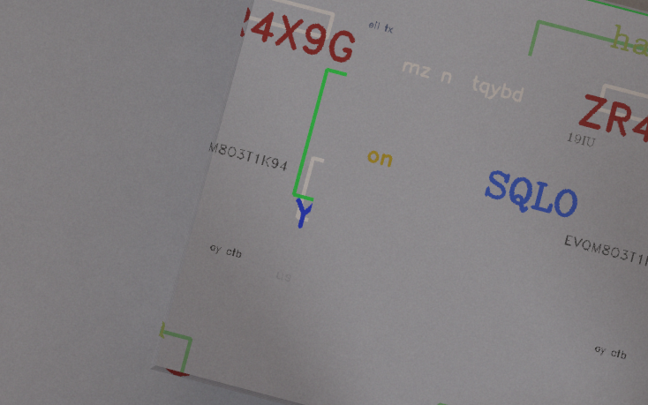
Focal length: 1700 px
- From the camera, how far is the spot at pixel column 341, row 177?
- 25.3 centimetres.
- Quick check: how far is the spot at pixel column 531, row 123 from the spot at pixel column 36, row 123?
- 8.4 centimetres.
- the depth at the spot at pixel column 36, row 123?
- 28.3 centimetres.
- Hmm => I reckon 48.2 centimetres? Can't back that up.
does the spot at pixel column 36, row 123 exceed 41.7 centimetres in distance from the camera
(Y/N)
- N.
